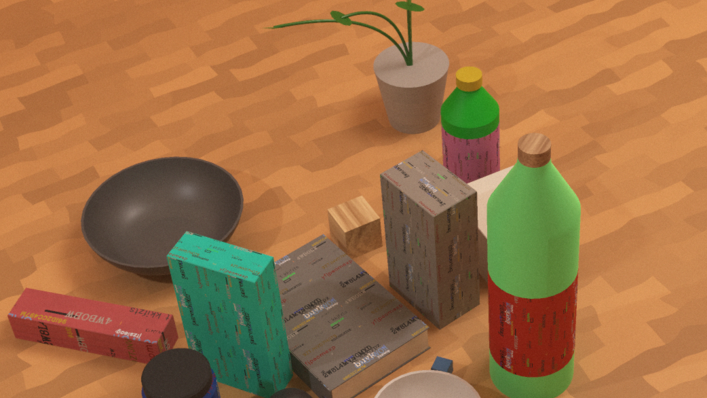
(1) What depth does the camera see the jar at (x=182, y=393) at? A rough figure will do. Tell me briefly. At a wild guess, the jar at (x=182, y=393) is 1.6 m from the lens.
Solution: Seen from the camera, the jar at (x=182, y=393) lies at a depth of 1.3 m.
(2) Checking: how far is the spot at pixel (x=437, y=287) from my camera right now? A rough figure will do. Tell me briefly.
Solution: The spot at pixel (x=437, y=287) sits 1.4 m from the camera.
